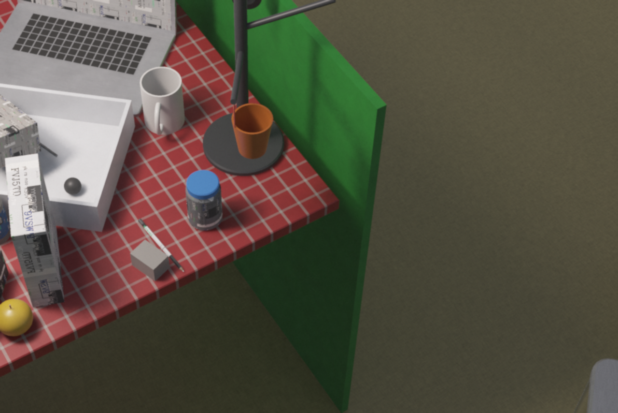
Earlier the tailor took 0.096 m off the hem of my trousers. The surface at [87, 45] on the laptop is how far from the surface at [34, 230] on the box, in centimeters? Taking depth into account, the surface at [34, 230] on the box and the surface at [87, 45] on the laptop are 65 centimeters apart.
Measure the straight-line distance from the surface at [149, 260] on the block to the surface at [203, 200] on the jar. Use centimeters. The segment joining the surface at [149, 260] on the block and the surface at [203, 200] on the jar has a length of 14 centimeters.
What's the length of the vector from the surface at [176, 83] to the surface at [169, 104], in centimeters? The vector from the surface at [176, 83] to the surface at [169, 104] has a length of 6 centimeters.
